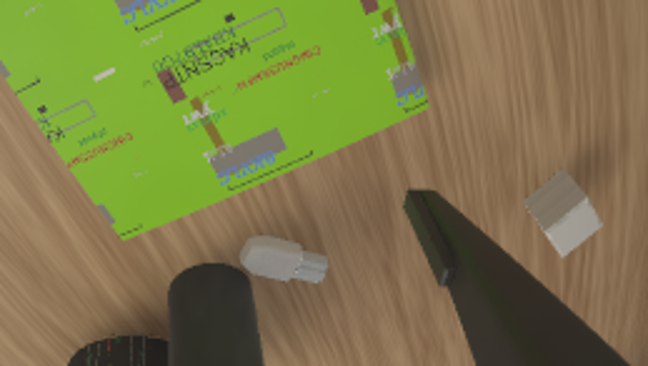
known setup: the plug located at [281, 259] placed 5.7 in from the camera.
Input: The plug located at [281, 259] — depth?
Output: 5.7 in
